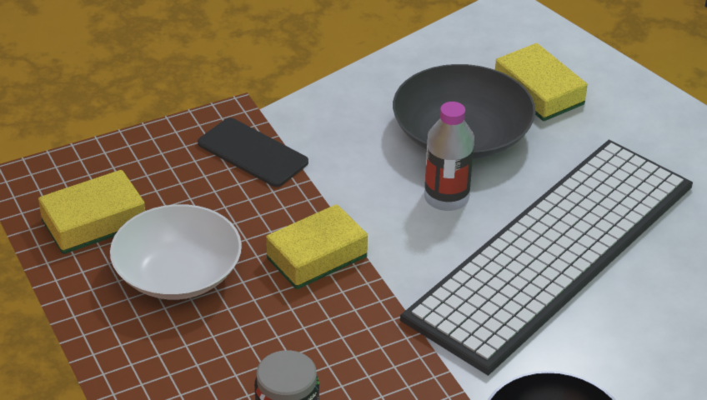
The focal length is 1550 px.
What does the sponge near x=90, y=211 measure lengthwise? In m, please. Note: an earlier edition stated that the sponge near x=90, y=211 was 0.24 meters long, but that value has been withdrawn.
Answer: 0.12 meters.
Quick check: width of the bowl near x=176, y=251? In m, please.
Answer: 0.15 meters.
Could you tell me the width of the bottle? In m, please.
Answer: 0.06 meters.
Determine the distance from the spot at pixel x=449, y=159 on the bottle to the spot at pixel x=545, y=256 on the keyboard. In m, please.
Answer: 0.17 meters.
